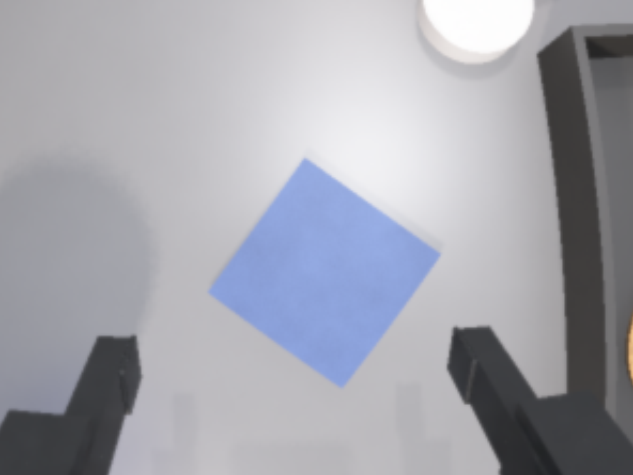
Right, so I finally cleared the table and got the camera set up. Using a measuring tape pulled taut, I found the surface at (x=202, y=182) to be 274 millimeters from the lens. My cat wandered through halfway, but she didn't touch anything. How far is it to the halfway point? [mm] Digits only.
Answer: 137
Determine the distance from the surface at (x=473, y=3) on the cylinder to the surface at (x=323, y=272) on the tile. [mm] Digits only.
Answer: 140
